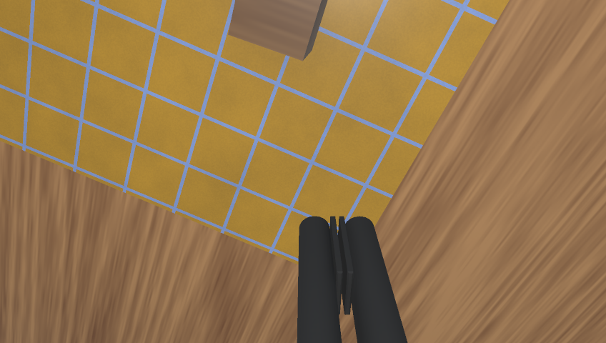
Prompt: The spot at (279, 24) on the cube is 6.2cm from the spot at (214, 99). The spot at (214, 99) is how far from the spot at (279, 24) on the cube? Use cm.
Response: 6.2cm.

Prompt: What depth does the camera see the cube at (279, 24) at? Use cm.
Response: 14.2cm.

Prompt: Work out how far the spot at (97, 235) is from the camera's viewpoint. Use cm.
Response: 23.8cm.

